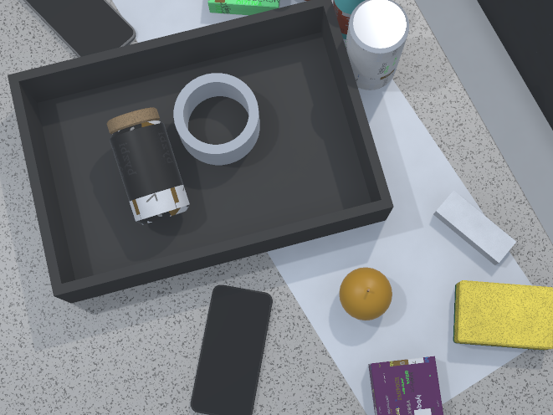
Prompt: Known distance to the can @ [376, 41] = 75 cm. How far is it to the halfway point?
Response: 37.5 cm.

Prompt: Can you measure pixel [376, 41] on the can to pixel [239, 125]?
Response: Approximately 16.8 cm.

